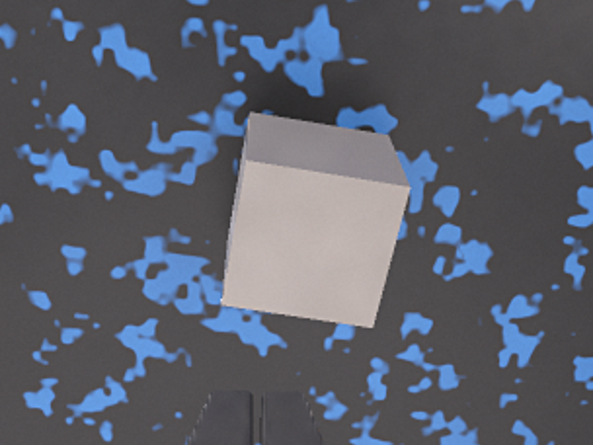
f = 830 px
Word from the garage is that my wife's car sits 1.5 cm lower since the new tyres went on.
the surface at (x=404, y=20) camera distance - 18 cm
